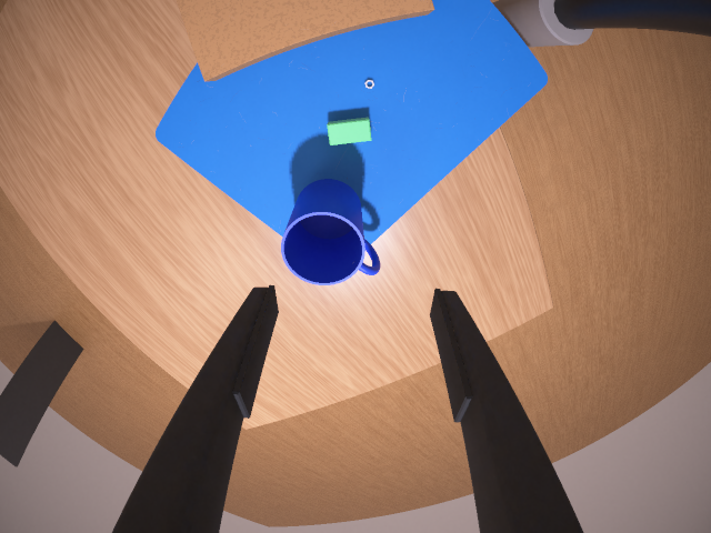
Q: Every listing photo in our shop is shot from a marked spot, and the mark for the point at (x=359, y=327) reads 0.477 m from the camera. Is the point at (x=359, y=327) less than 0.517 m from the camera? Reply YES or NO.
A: YES
